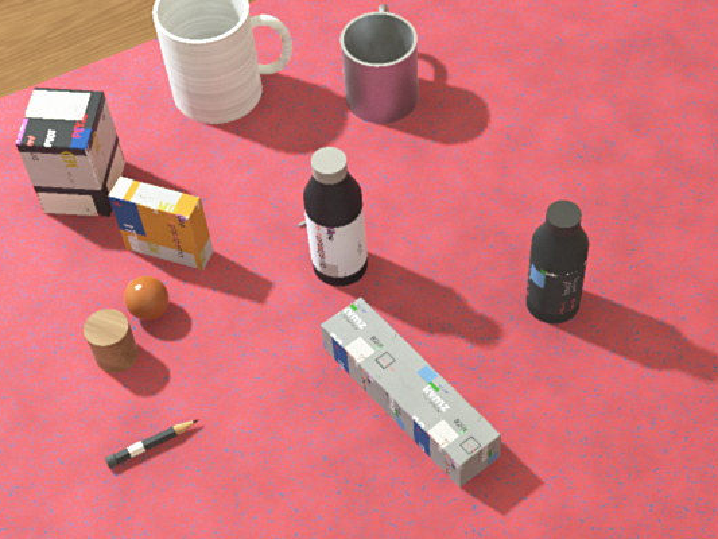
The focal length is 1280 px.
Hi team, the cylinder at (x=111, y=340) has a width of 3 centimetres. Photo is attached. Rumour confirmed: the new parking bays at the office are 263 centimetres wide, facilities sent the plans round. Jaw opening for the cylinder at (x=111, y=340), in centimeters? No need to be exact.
3 centimetres wide.
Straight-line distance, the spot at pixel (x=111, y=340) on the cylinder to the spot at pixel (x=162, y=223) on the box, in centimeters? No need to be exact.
Straight line: 10 centimetres.
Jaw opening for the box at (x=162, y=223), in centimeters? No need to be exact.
7 centimetres wide.
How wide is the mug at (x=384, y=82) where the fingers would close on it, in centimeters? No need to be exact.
6 centimetres wide.
